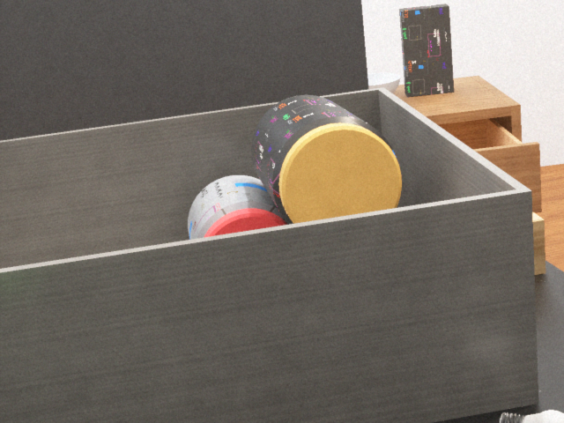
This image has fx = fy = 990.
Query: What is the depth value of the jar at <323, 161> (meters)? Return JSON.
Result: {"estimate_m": 0.586}
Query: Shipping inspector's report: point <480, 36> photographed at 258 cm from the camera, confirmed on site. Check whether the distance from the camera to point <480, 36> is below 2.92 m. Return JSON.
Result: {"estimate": true}
